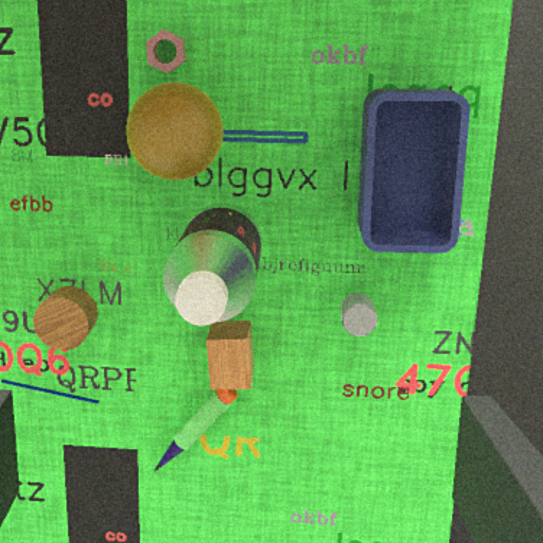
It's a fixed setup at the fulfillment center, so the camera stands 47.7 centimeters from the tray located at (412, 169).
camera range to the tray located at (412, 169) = 47.7 centimeters
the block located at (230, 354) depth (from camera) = 48.8 centimeters
